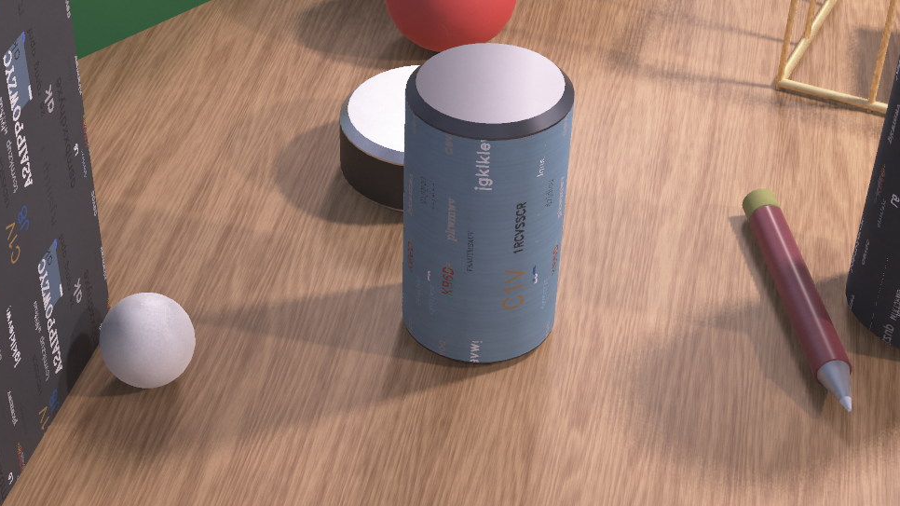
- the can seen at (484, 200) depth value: 0.66 metres
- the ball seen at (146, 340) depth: 0.69 metres
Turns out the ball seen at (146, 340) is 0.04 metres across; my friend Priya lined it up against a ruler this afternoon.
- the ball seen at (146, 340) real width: 0.04 metres
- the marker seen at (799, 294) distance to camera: 0.76 metres
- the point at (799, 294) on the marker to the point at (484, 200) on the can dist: 0.17 metres
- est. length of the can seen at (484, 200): 0.14 metres
